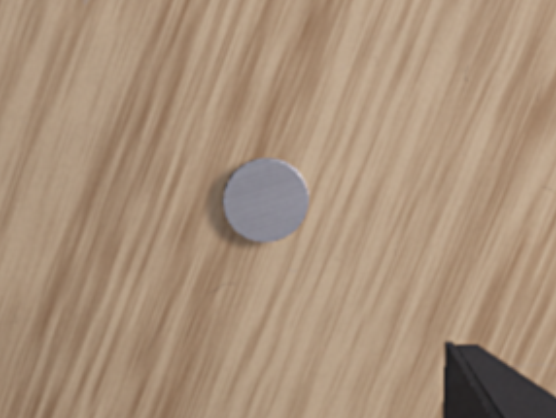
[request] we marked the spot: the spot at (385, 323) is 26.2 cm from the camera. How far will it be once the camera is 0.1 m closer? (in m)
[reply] 0.162
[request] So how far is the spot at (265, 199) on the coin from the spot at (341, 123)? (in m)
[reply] 0.024
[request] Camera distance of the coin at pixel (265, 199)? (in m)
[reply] 0.25
